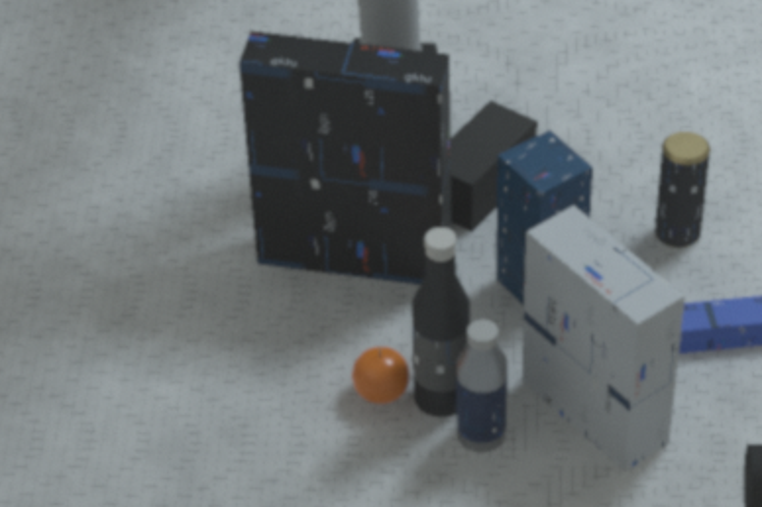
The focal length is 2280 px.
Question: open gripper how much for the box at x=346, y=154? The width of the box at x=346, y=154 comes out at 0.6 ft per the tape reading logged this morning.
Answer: 0.6 ft

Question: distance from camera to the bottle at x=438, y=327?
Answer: Around 6.3 ft

